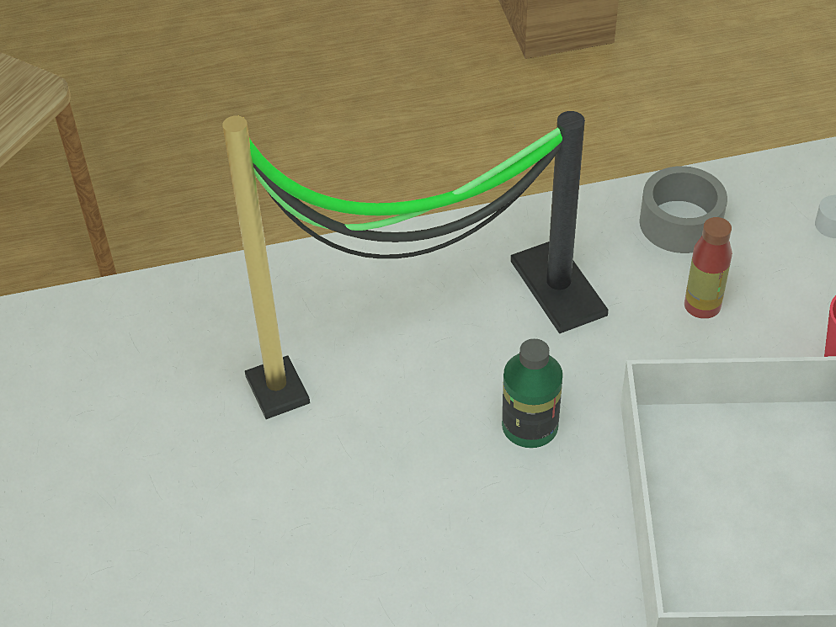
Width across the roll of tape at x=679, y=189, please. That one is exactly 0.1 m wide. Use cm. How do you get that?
True size = 10.0 cm (as stated)
Answer: 10.0 cm
